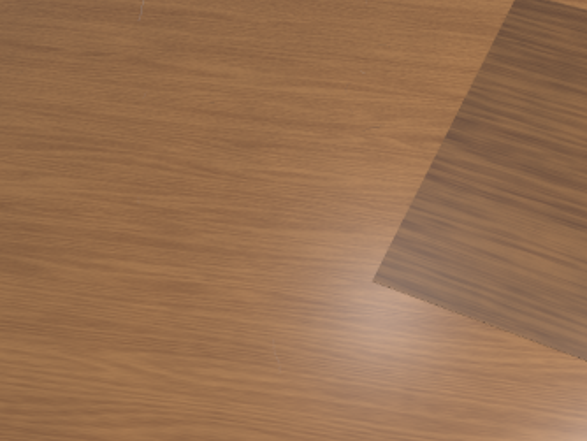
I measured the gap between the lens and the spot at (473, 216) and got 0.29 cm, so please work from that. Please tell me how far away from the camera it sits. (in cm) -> I think there's been a mix-up: it looks like 37.3 cm, not 0.29 cm.
